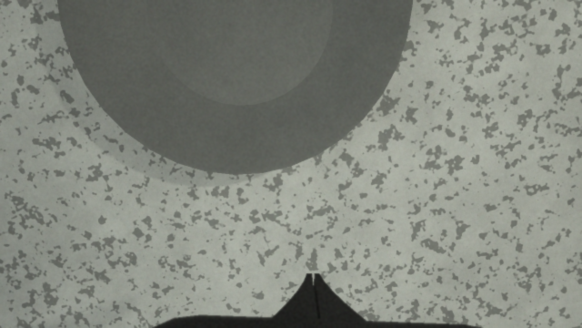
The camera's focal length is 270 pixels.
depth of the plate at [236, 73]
around 7.9 inches
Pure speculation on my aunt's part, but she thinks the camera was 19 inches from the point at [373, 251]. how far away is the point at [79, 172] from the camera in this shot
around 8.5 inches
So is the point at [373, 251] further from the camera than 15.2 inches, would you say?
no
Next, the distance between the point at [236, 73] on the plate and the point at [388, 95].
around 4.5 inches
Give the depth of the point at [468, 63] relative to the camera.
around 8.1 inches
